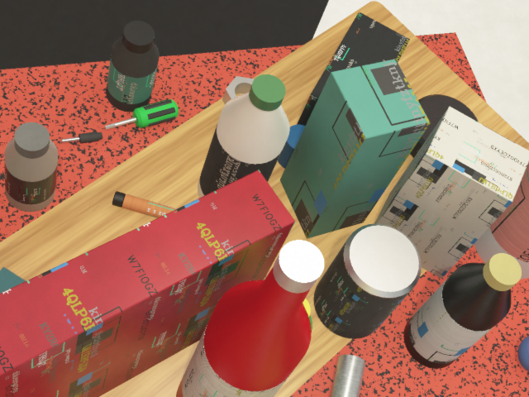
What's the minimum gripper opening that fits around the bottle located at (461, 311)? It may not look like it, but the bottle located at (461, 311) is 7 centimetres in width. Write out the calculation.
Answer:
Real size ≈ 7.0 cm (as stated)
No estimate is needed, so the answer is 7.0 cm.
